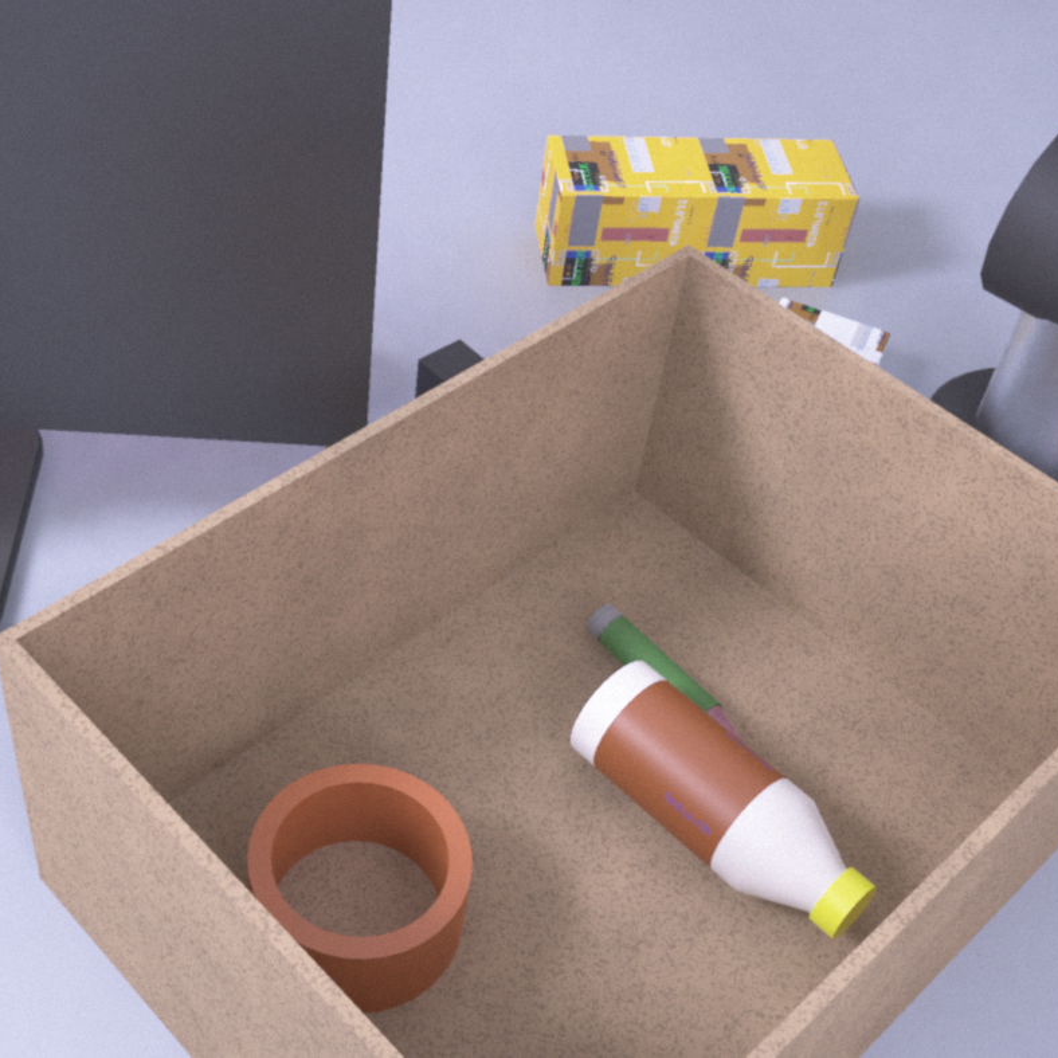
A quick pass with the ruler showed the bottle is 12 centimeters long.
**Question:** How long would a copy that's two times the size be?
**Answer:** It works out to 24 centimeters.

